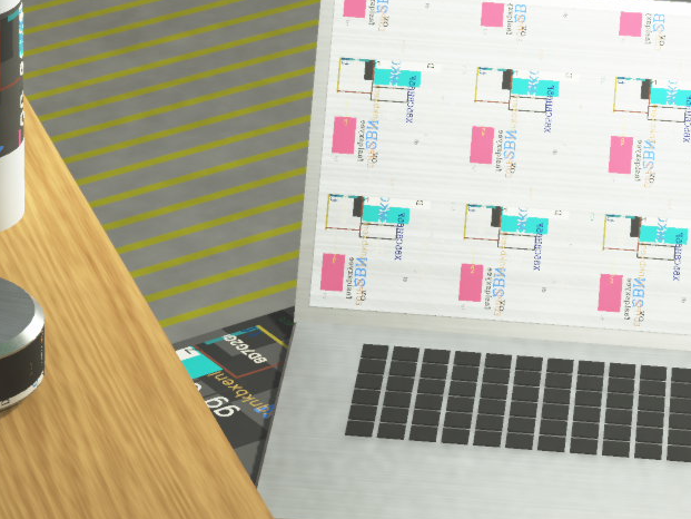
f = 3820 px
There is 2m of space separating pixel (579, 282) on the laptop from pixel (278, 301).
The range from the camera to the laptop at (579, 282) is 2.4m.
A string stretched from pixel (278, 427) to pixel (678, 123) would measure 0.3m.
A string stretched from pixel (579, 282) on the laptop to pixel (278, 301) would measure 2m.
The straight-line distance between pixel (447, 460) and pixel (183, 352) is 0.2m.
